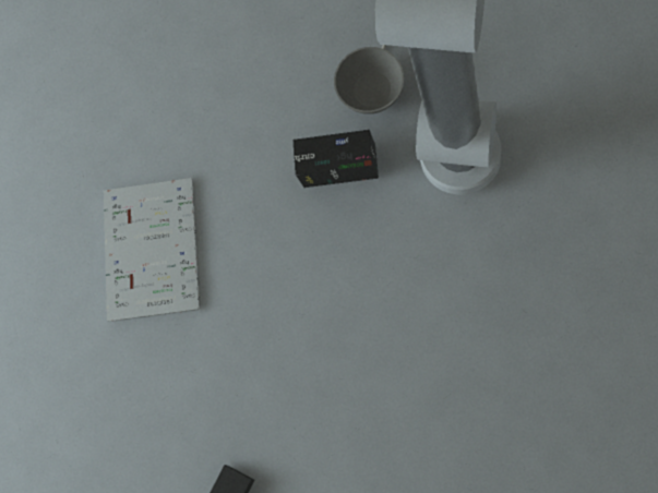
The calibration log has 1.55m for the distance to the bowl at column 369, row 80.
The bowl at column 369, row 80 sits 1.55m from the camera.
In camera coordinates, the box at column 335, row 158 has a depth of 1.47m.
